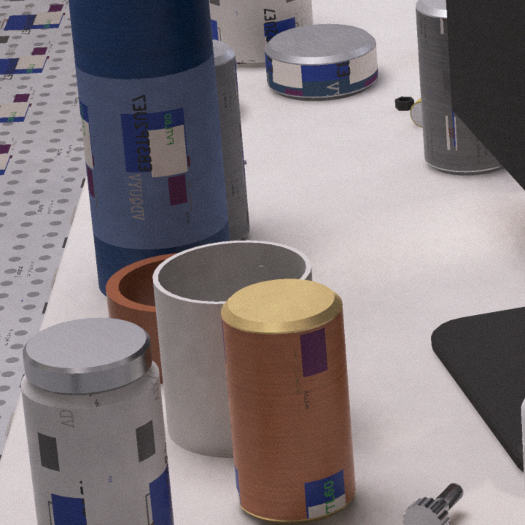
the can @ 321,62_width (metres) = 0.08
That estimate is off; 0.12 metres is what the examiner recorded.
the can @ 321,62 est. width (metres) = 0.12
